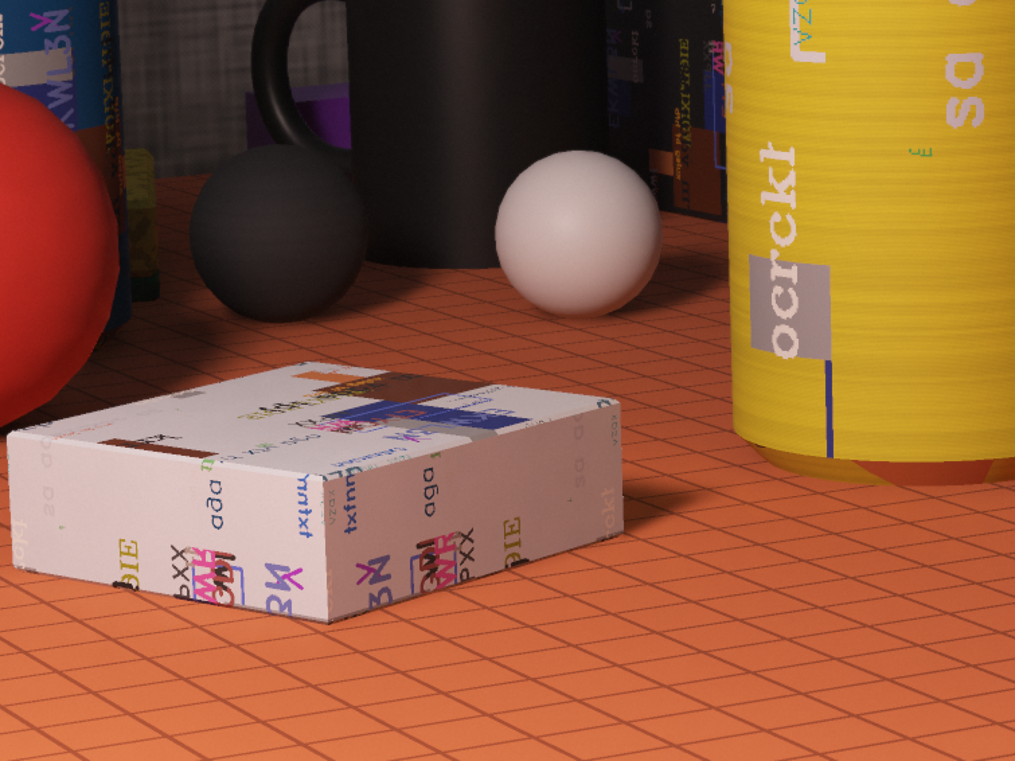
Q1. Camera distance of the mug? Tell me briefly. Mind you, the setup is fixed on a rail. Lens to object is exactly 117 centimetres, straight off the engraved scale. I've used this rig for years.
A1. The answer is 117 centimetres.

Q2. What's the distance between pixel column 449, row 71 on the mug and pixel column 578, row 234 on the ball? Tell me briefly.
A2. 11.4 centimetres

